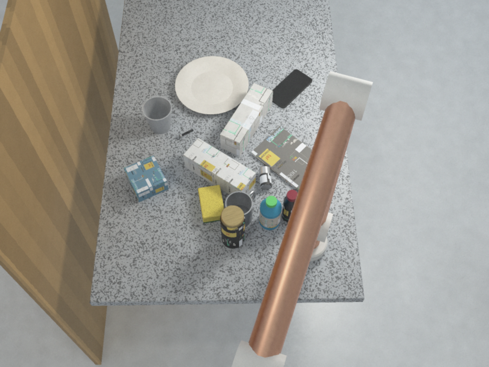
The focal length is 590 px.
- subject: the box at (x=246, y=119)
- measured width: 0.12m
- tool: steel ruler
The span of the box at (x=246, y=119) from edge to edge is 0.12m.
